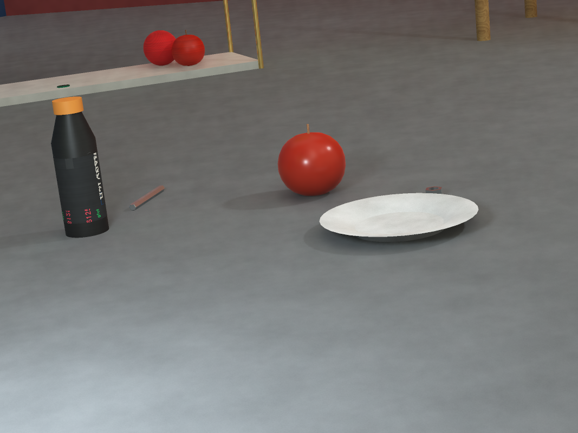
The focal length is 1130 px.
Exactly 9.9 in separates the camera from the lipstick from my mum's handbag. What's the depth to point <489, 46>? 88.8 in
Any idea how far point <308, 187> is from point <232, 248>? 6.5 in
